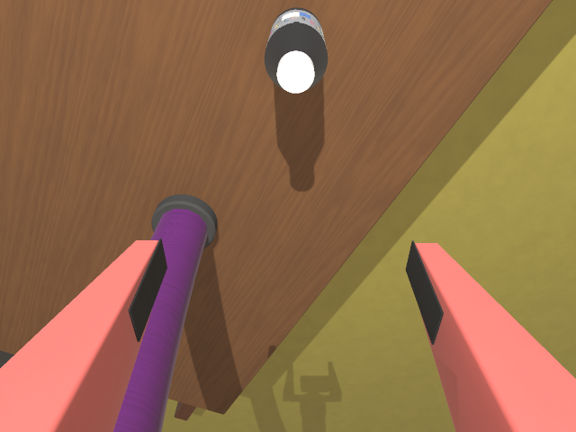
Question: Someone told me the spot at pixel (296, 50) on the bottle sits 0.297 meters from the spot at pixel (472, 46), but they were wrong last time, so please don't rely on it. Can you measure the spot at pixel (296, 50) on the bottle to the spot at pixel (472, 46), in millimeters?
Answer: 232 mm

